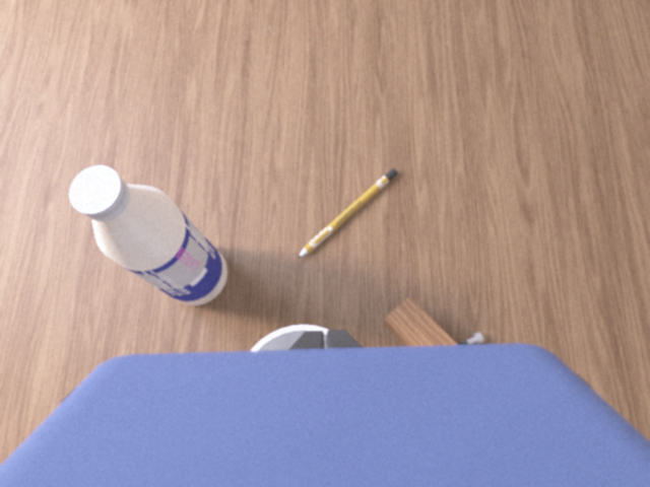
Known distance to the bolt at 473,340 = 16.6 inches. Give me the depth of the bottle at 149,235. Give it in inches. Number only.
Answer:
13.3
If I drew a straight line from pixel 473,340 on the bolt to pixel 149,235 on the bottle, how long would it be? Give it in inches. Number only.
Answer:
10.2
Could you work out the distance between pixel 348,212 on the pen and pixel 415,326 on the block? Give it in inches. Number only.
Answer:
4.7
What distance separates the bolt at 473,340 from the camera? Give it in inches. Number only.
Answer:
16.6
